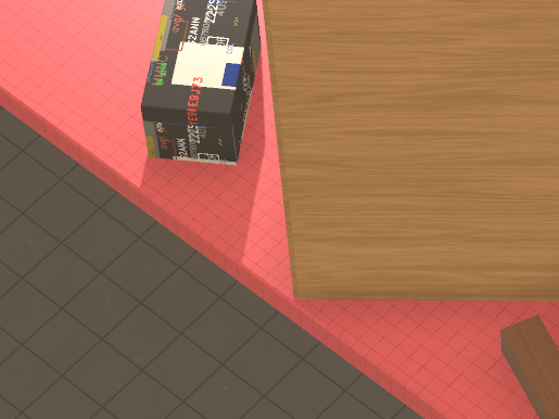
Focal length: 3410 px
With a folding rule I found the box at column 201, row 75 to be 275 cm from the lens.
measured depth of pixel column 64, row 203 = 366 cm.
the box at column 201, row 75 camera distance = 275 cm.
